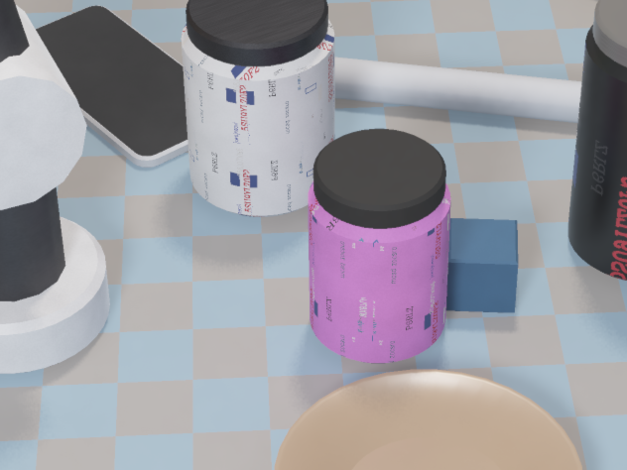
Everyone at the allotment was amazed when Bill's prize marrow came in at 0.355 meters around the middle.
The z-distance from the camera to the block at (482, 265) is 1.047 meters.
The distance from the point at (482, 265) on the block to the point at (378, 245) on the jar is 0.088 meters.
